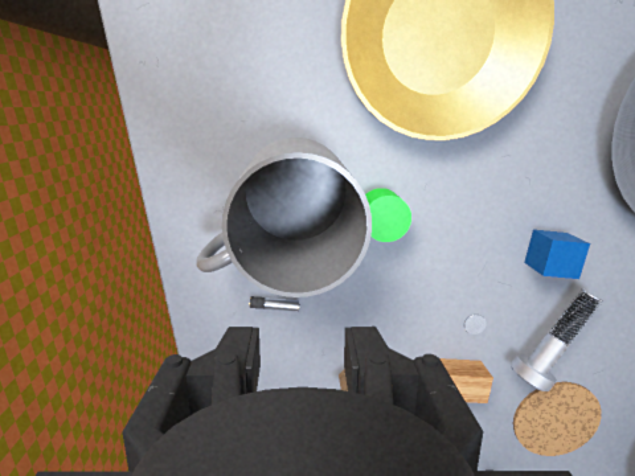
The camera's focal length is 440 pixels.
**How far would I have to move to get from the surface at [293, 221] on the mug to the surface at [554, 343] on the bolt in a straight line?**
About 25.5 centimetres.

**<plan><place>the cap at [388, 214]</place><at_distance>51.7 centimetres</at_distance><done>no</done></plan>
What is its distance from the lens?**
35.3 centimetres from the camera.

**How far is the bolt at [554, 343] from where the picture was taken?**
The depth is 40.2 centimetres.

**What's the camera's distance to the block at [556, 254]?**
It's roughly 37.2 centimetres from the lens.

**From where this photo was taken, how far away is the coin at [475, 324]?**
That's 42 centimetres.

